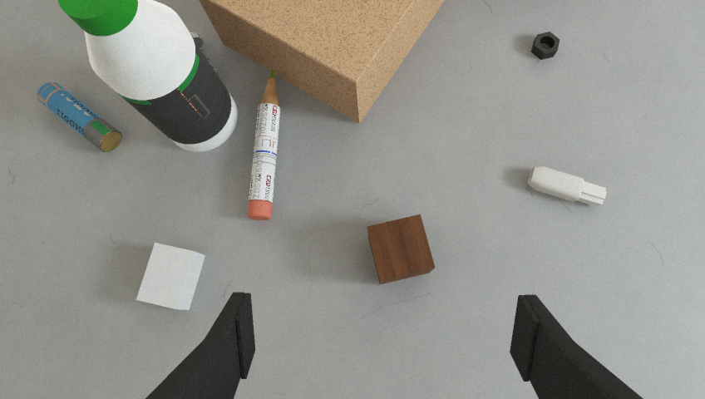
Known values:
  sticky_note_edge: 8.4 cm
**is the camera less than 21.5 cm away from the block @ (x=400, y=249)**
no

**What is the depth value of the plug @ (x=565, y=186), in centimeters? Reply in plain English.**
About 29.5 cm.

